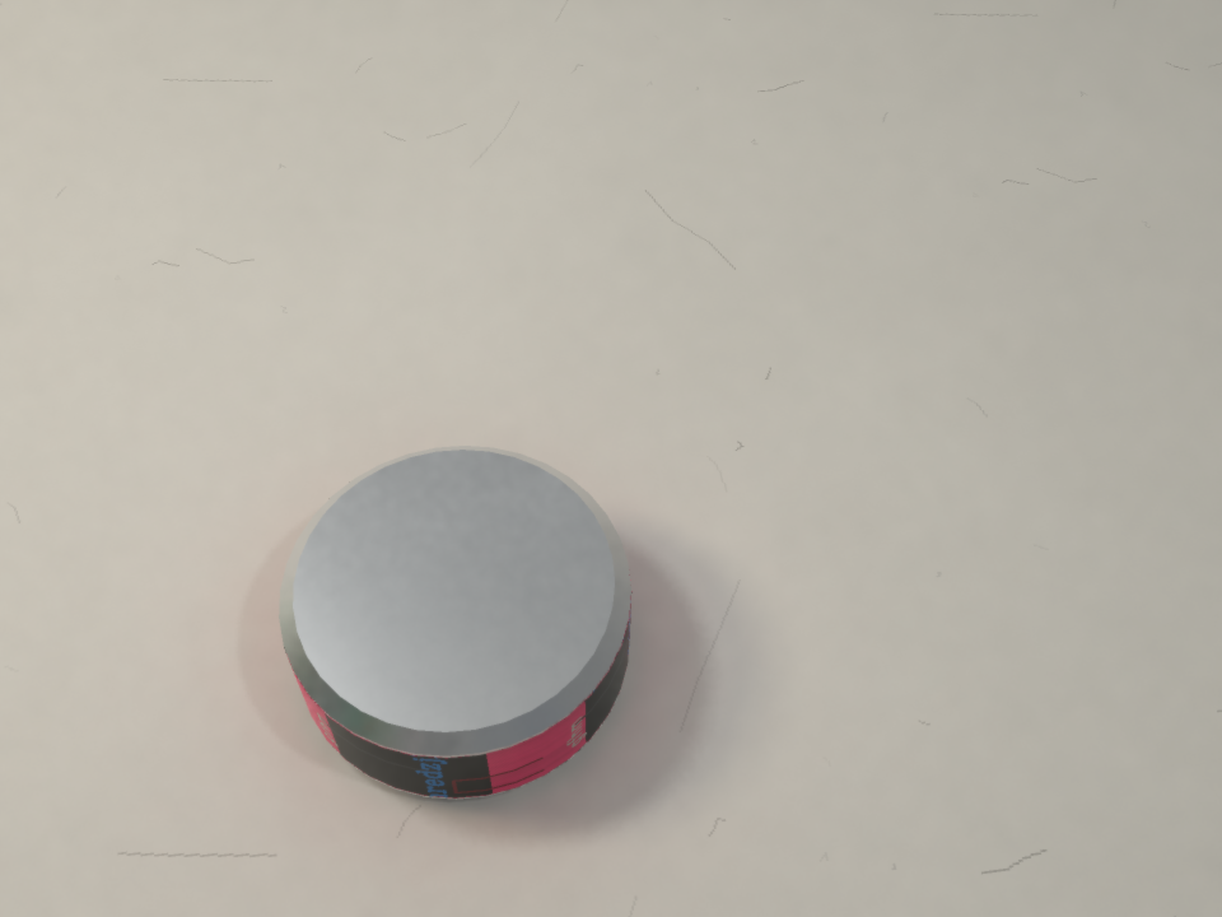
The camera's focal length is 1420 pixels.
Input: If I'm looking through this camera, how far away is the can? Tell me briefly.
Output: Roughly 334mm from the viewpoint.
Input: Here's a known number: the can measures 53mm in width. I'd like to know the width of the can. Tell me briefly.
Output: 53mm
